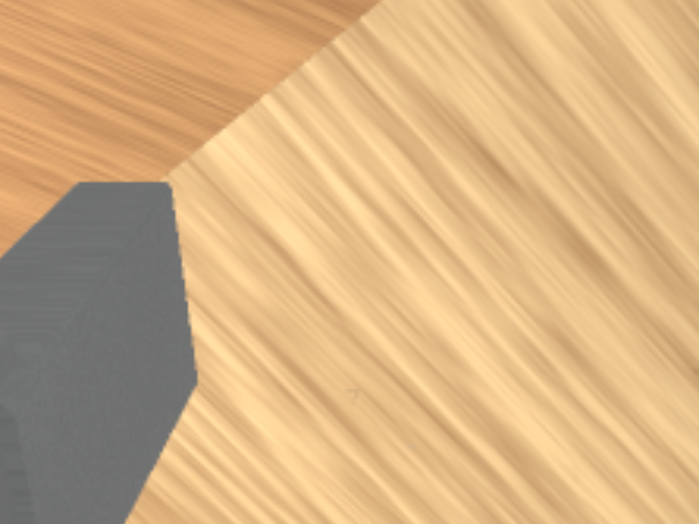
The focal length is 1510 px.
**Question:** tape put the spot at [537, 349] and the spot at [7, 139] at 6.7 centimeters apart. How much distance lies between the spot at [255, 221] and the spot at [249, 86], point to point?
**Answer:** 1.7 centimeters

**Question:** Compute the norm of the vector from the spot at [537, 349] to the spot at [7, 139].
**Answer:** 6.7 centimeters

